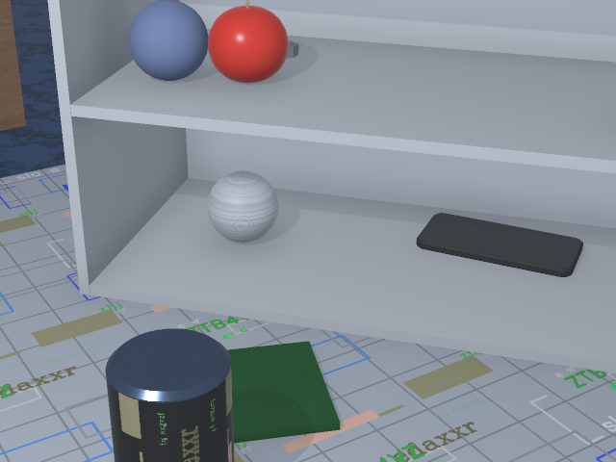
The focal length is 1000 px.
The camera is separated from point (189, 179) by 107.4 centimetres.
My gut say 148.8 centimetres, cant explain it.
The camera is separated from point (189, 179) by 107.4 centimetres.
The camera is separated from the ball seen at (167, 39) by 80.7 centimetres.
